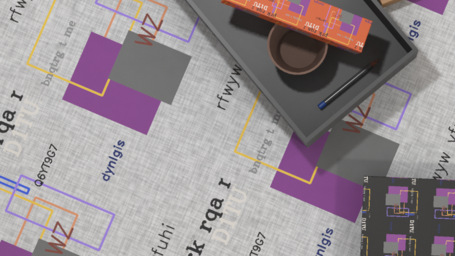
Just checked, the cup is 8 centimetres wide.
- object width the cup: 8 centimetres.
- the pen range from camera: 344 centimetres.
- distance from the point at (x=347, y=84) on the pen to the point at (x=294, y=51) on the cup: 9 centimetres.
